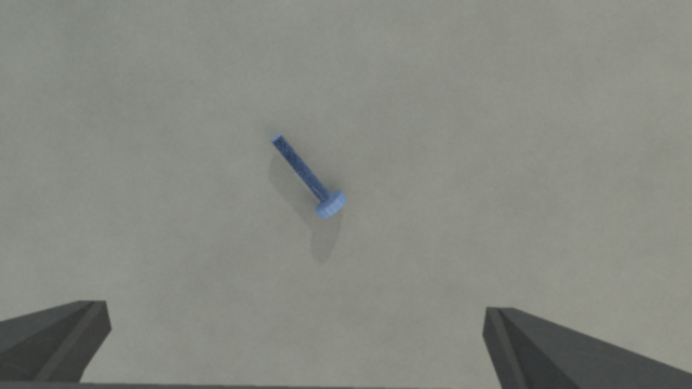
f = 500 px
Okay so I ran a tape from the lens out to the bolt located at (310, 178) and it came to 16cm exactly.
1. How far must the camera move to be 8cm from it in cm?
8
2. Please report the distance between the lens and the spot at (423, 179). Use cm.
16.7
